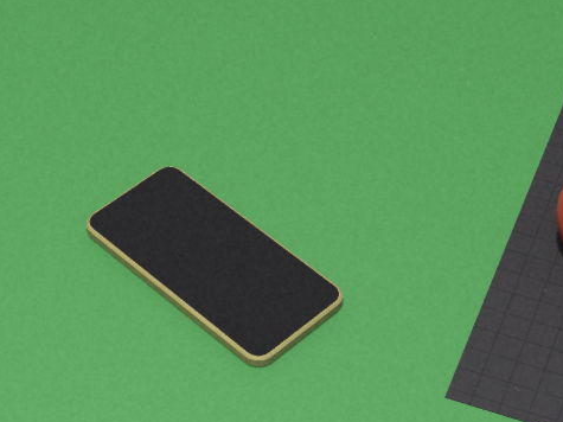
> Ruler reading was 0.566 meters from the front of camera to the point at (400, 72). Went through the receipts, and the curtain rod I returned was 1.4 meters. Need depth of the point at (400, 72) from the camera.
0.566 meters
